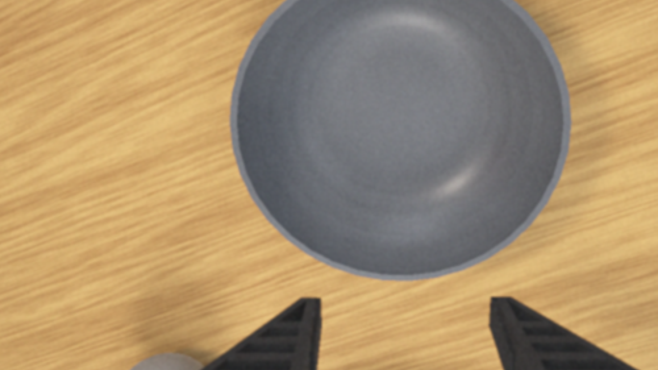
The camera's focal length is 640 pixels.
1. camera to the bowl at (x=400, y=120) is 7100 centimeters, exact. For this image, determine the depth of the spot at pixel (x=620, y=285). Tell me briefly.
I'd say 32 centimeters.
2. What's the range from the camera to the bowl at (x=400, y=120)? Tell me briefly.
About 30 centimeters, going by the photo. Is 7100 centimeters a typo?
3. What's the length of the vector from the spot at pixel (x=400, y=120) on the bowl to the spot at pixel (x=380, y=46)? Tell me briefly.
The distance is about 4 centimeters.
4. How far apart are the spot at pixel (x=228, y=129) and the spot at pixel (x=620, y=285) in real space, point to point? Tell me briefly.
~21 centimeters
